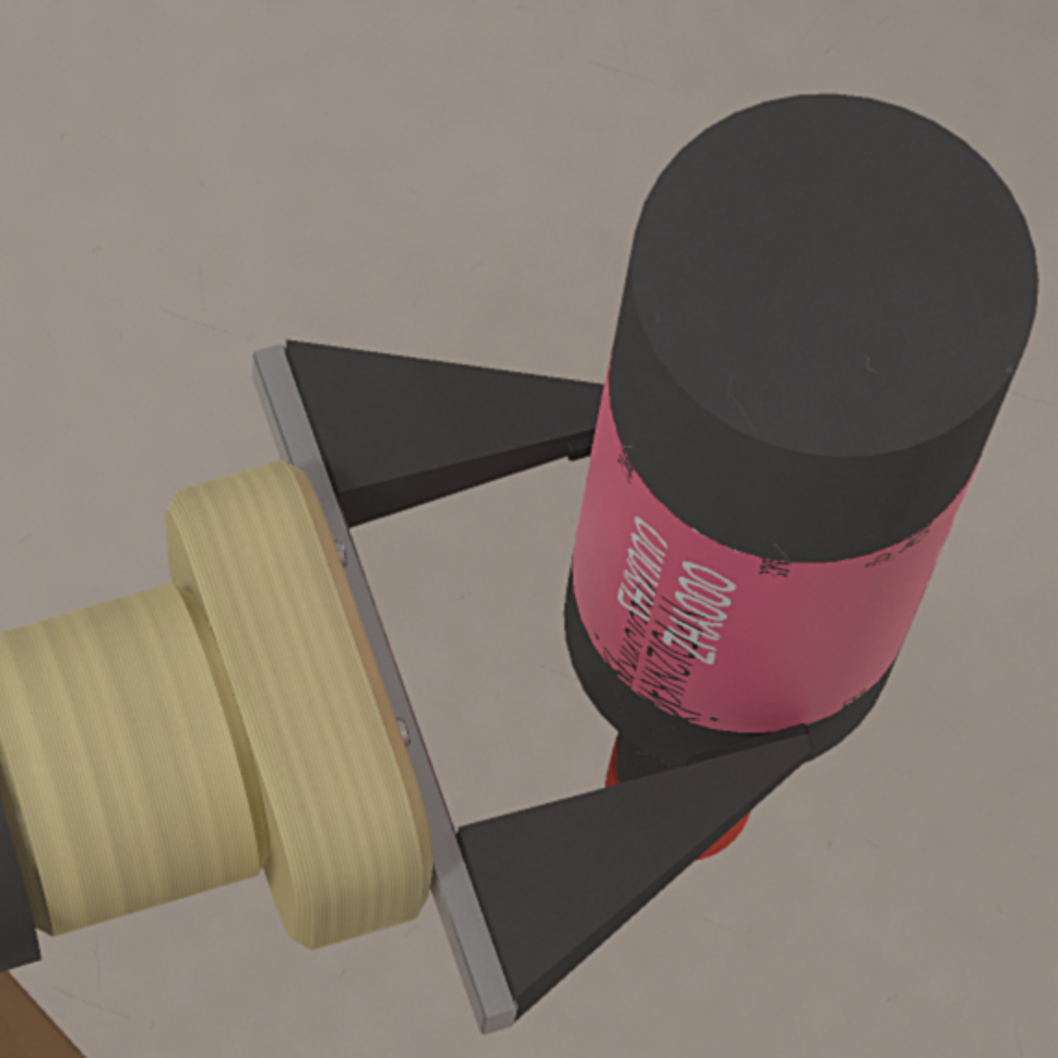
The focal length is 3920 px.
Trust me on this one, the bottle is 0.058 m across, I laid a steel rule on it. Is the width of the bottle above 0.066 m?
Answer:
No.
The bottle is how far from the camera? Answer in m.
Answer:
About 0.57 m.
